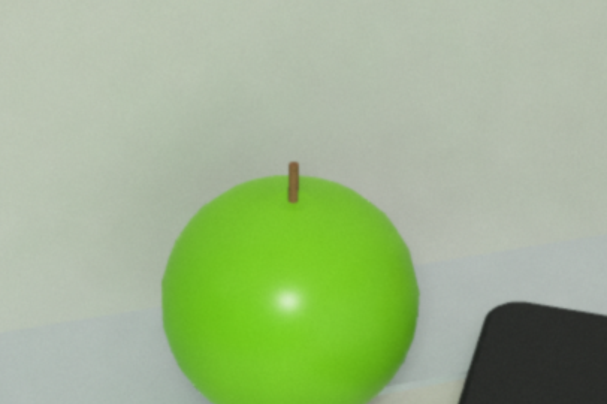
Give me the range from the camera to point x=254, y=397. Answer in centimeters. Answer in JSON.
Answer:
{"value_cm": 49}
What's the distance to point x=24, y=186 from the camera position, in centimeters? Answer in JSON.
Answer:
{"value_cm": 53}
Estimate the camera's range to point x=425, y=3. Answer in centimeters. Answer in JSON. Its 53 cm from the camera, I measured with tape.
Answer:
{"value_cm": 53}
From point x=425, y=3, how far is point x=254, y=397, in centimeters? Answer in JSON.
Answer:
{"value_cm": 11}
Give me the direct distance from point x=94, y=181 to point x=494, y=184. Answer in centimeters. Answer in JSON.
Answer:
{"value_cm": 11}
